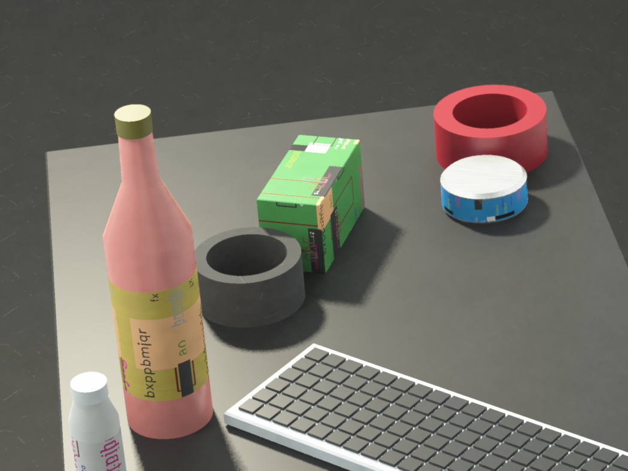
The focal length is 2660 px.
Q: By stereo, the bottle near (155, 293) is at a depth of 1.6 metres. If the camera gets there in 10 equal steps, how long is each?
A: 0.16 metres
